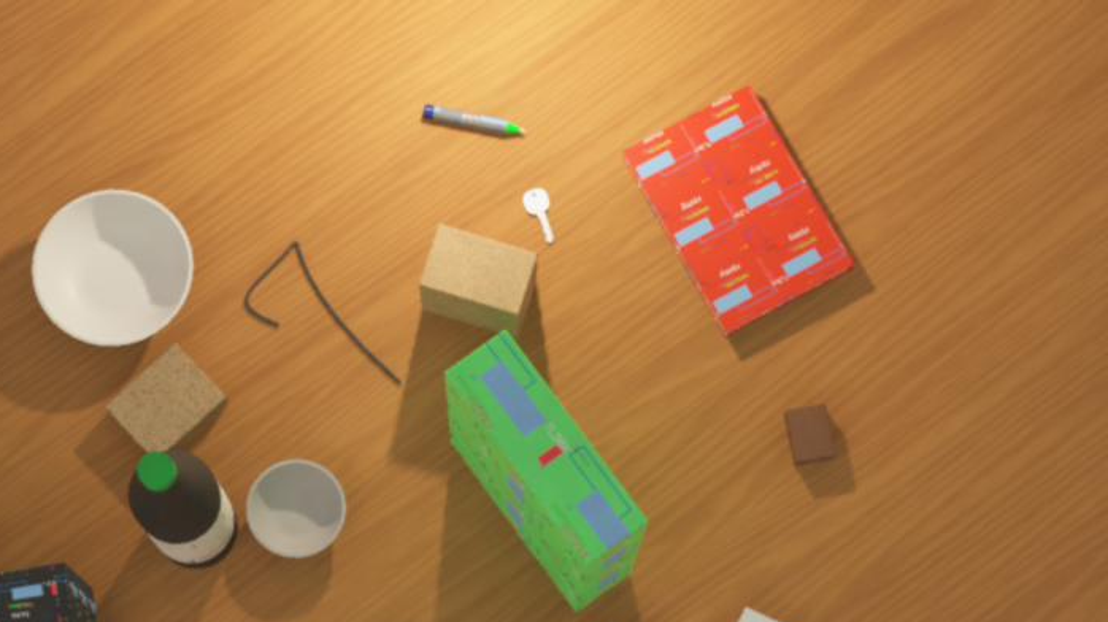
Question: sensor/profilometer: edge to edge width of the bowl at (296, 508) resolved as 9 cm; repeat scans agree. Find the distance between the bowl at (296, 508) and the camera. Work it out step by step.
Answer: True size ≈ 9.0 cm (given)
Edge pixels: (246, 508), (345, 508)
Size in the image = 345 − 246 = 99 px
Focal length ≈ 2710 px
Depth = focal length × true size ÷ size in the image = 2710 × 9.0 ÷ 99 = 246.4 cm
